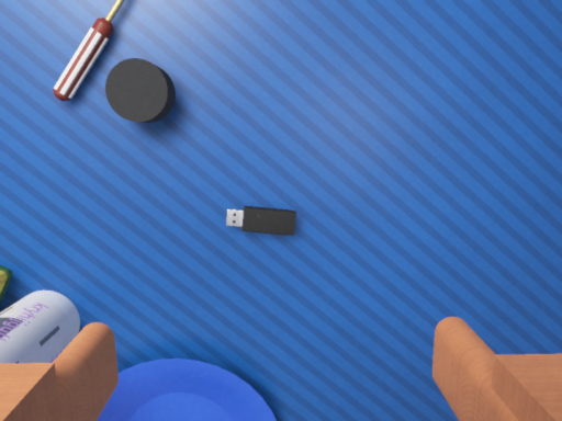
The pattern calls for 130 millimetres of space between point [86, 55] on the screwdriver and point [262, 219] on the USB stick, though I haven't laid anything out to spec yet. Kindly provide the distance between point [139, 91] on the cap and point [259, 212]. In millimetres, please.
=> approximately 114 millimetres
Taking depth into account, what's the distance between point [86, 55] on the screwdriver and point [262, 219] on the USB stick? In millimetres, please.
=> approximately 162 millimetres
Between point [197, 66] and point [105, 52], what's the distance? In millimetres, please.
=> approximately 63 millimetres
